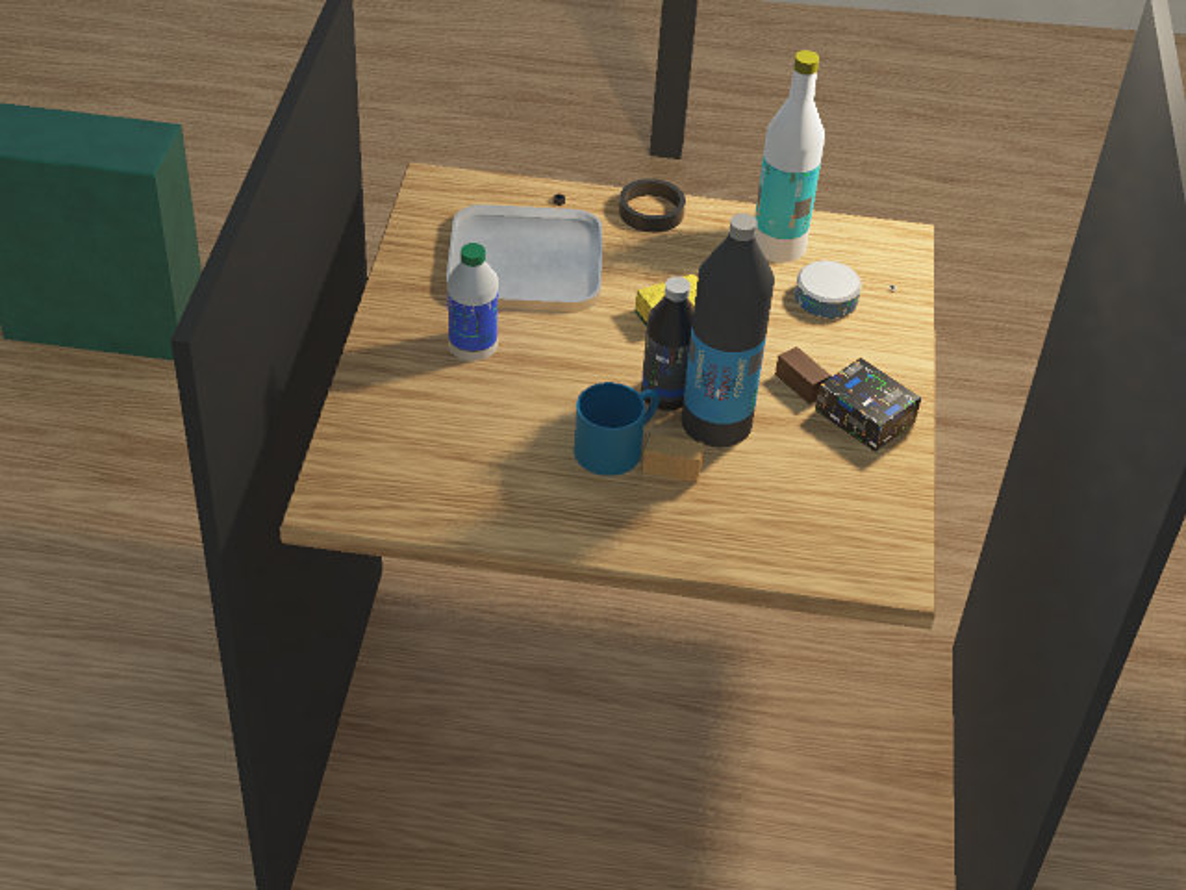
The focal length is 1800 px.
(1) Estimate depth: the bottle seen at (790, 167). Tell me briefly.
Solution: It's 2.34 m away.
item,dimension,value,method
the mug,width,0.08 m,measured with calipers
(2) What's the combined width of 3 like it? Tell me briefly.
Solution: It works out to 0.24 m.
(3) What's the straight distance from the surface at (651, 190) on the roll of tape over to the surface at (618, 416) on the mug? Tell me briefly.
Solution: 0.49 m
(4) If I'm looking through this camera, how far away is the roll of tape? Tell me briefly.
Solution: The camera is 2.58 m from the roll of tape.
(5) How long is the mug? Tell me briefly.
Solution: 0.11 m end to end.
